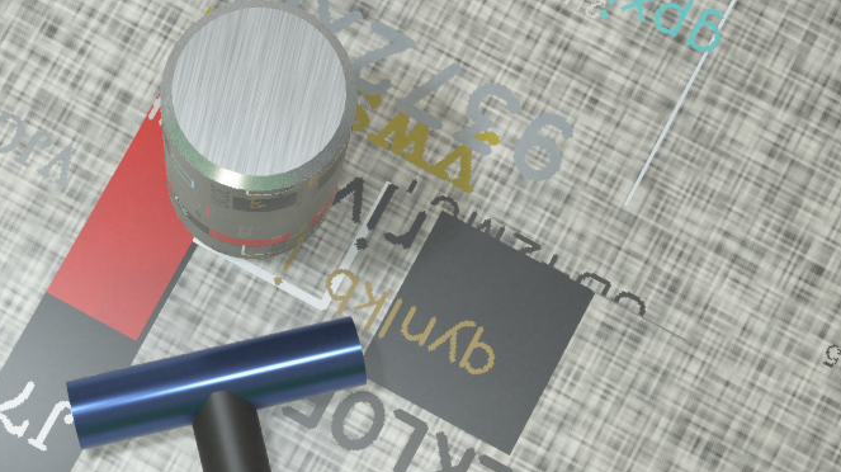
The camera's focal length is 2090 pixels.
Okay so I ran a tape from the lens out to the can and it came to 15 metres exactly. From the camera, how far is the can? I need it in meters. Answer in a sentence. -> Roughly 0.691 metres. The 15 metres figure must have the wrong number or unit.
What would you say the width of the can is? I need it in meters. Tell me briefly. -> Around 0.063 metres, I'd say.
